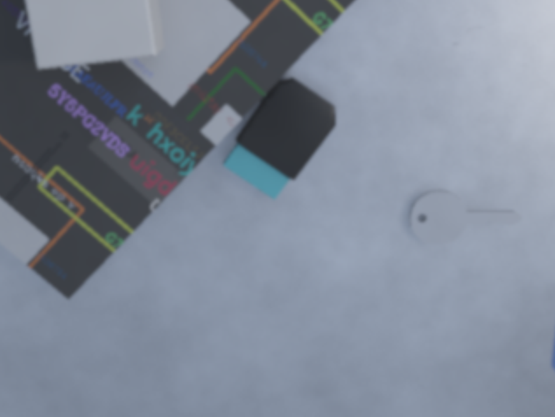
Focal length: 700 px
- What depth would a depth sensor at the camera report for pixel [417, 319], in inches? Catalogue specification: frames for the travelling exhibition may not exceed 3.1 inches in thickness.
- 13.3 inches
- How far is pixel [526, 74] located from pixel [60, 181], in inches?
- 8 inches
